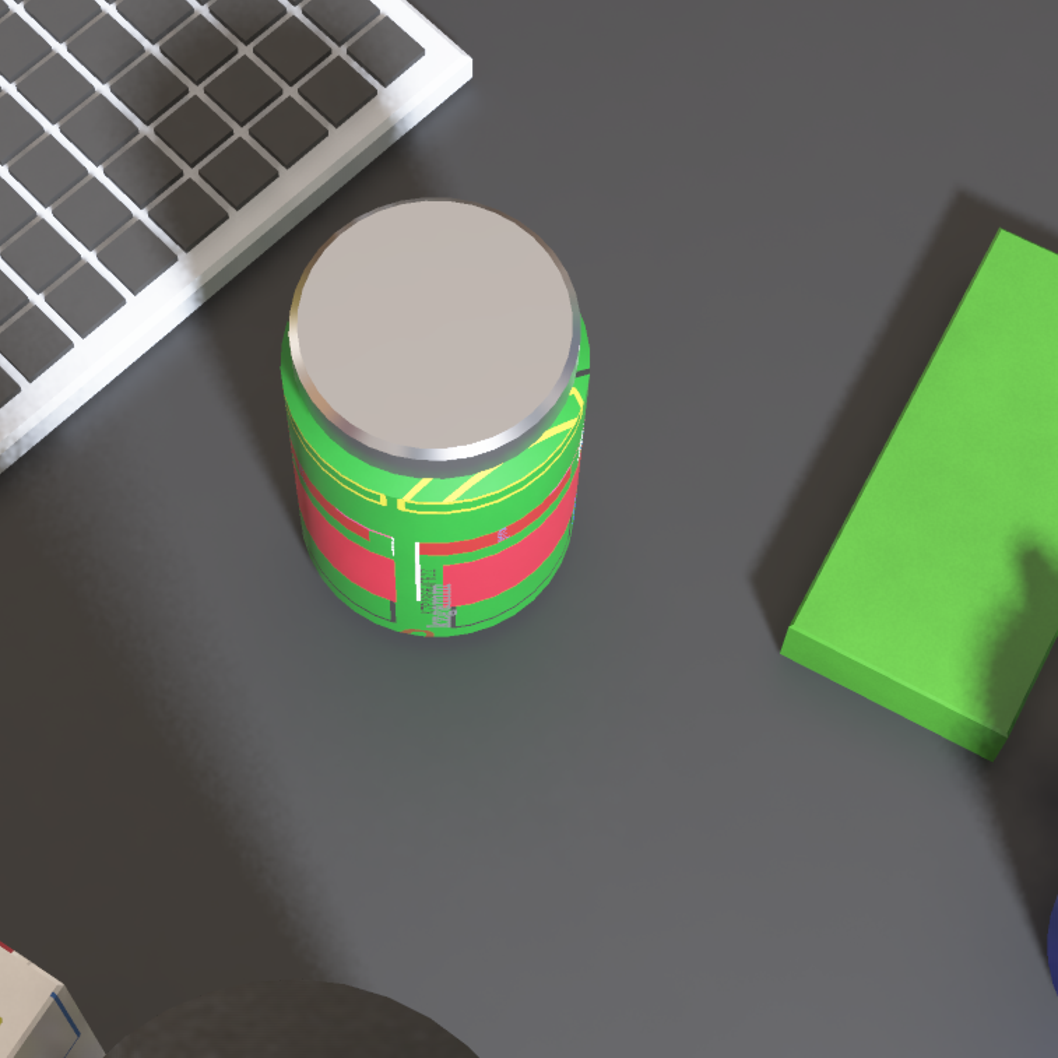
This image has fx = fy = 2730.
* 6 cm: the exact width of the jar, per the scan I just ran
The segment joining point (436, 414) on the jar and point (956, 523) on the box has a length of 14 cm.
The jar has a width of 6 cm.
